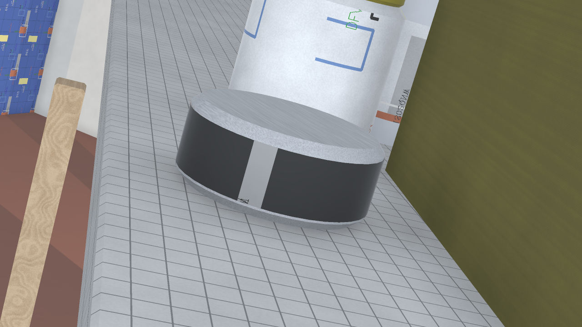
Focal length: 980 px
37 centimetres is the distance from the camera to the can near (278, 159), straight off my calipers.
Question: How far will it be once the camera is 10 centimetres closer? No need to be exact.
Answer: 27 centimetres

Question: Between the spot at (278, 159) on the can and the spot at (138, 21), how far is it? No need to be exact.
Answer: about 48 centimetres

